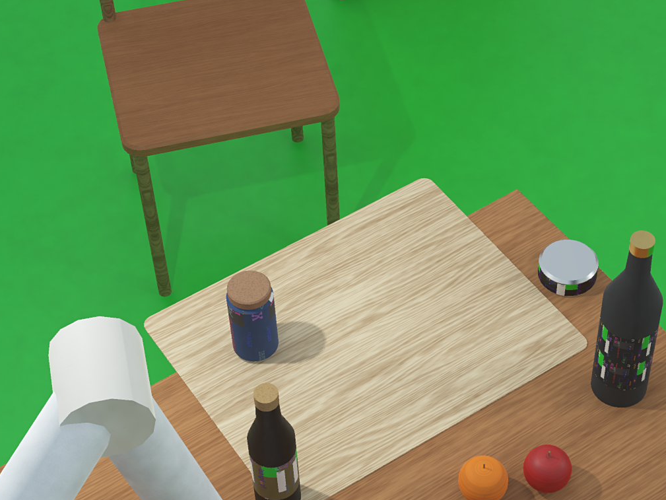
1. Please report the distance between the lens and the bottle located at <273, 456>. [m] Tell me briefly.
The camera is separated from the bottle located at <273, 456> by 1.94 meters.
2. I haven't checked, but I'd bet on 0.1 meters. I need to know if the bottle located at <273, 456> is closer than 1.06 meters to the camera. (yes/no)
no
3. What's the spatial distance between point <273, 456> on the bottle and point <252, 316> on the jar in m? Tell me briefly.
Point <273, 456> on the bottle and point <252, 316> on the jar are 0.25 meters apart.
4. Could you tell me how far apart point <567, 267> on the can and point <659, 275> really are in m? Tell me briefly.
Point <567, 267> on the can and point <659, 275> are 1.2 meters apart.
